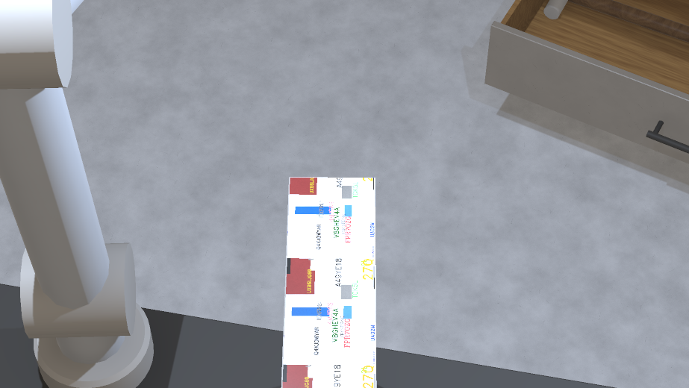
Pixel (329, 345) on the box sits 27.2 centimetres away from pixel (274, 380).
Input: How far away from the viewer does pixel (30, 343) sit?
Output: 110.9 centimetres
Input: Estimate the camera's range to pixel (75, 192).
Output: 89.9 centimetres
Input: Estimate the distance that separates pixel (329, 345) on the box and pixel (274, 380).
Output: 27.2 centimetres
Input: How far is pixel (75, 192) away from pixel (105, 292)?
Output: 12.2 centimetres
